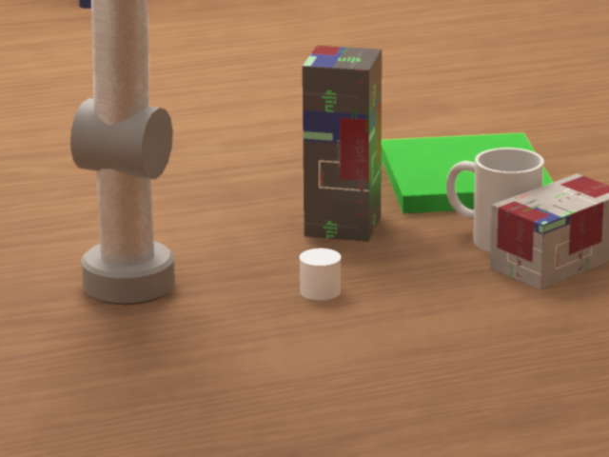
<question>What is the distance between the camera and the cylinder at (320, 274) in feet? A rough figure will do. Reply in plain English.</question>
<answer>It's about 7 feet away.</answer>
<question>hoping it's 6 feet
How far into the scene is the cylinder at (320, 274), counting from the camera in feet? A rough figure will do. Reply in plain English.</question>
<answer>Roughly 7 feet.</answer>
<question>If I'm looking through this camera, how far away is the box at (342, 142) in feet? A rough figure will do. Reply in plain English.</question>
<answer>7 feet.</answer>
